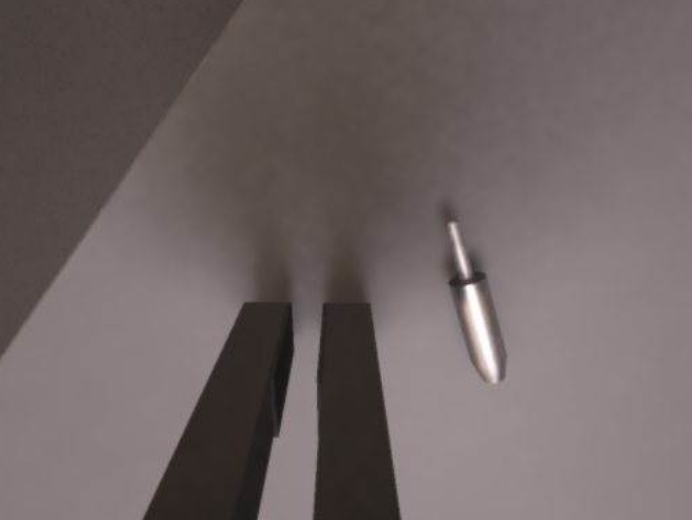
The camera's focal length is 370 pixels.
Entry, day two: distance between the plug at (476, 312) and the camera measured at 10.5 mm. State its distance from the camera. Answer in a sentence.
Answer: That 10.5 mm doesn't fit this picture. I'd estimate 10.5 centimeters.
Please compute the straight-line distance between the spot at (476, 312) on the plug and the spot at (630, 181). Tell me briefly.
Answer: Roughly 5.5 centimeters in a straight line.
